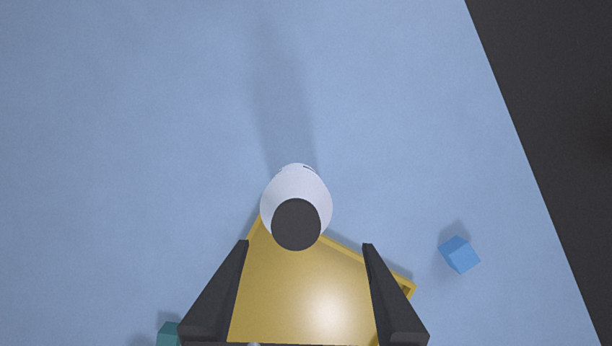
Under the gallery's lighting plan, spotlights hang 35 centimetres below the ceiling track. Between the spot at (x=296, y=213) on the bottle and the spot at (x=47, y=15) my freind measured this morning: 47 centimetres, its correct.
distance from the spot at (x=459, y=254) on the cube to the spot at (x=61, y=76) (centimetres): 62
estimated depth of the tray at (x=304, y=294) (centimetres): 45
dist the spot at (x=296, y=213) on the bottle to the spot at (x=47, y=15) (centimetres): 47
